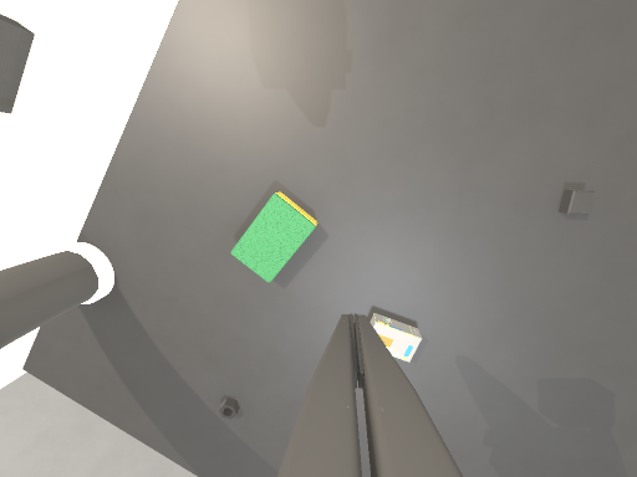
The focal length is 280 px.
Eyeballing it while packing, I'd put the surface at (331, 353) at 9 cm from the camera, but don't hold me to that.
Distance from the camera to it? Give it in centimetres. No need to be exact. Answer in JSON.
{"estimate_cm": 11}

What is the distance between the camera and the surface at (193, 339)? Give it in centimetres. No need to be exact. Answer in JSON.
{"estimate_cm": 42}

